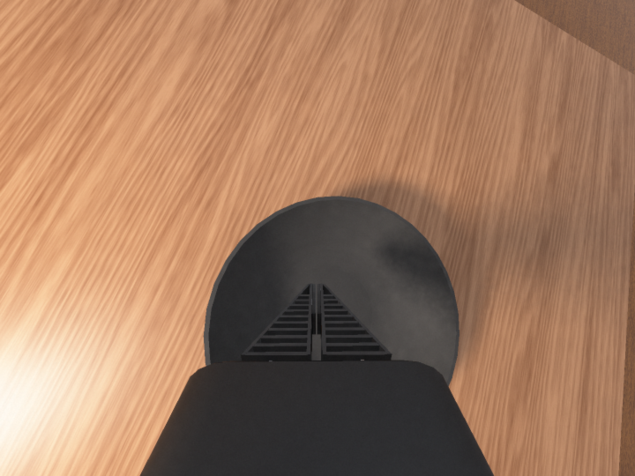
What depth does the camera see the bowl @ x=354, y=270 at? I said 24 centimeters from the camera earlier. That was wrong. 22.6 centimeters
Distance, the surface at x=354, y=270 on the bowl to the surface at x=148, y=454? 21.2 centimeters
